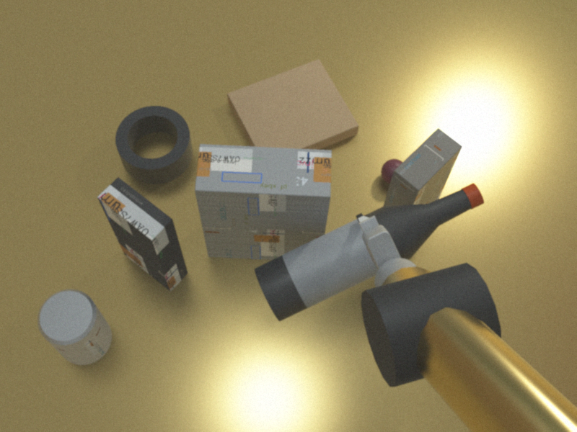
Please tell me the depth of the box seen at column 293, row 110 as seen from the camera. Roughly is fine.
118 cm

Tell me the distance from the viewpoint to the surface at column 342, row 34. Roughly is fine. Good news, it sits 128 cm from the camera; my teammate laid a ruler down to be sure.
128 cm

